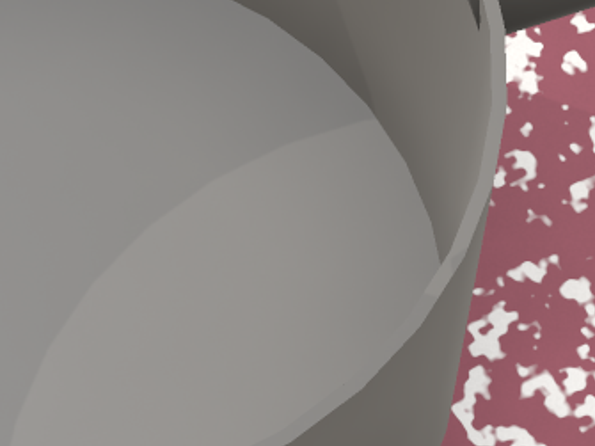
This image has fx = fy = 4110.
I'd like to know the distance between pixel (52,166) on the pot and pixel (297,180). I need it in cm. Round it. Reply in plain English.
As the crow flies, pixel (52,166) on the pot to pixel (297,180) is 6 cm.
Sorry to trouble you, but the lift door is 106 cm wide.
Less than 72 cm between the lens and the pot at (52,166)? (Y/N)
N
